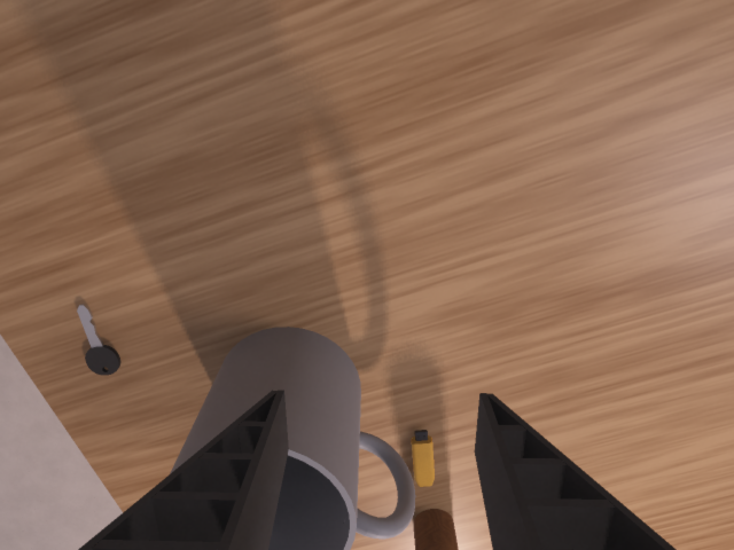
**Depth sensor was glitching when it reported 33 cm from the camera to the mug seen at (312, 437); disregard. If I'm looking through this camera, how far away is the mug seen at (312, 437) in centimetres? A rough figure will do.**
24

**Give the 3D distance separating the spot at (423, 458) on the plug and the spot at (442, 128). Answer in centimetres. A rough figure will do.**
21

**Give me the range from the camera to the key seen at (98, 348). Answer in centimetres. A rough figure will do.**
33

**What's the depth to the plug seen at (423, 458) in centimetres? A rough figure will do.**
35

